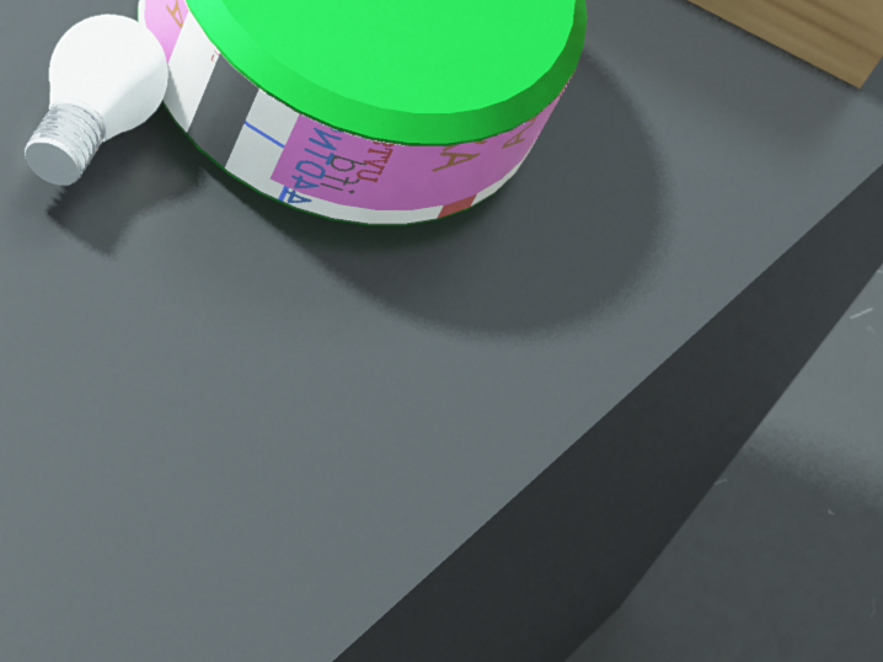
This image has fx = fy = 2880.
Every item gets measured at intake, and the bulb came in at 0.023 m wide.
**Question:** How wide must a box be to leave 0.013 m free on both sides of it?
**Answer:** 0.049 m.

